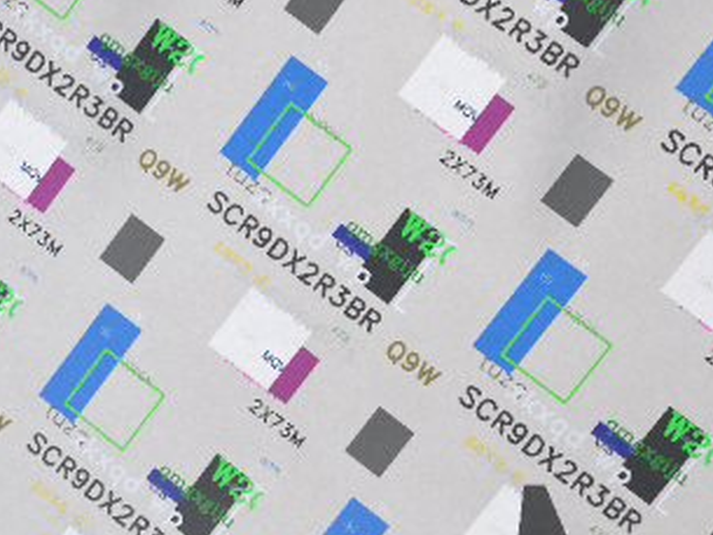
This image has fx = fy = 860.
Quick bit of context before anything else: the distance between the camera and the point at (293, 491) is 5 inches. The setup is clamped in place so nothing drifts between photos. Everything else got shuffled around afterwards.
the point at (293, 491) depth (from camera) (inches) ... 5
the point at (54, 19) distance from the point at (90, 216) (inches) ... 1
